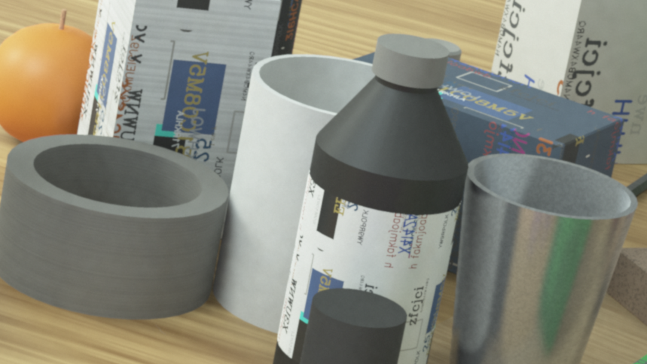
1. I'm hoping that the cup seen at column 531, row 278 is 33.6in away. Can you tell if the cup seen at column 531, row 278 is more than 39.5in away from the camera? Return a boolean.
true
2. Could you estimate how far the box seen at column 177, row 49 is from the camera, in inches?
Maybe 52.1in.
